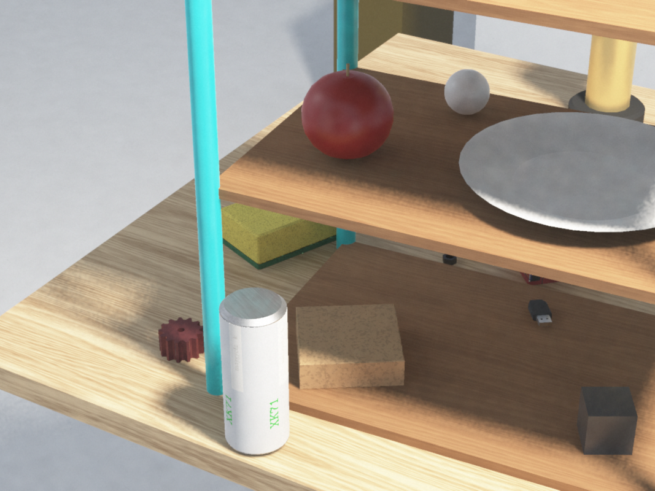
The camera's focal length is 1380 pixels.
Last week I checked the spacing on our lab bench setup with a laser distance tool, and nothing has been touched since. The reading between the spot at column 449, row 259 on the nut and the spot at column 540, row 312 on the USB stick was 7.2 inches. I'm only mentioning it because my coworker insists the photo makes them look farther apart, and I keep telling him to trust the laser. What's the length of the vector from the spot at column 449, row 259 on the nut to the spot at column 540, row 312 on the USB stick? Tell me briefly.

7.2 inches, as you mentioned.

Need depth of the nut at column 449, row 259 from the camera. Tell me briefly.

73.7 inches from the camera.

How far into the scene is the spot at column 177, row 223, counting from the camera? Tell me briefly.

Depth: 77.7 inches.

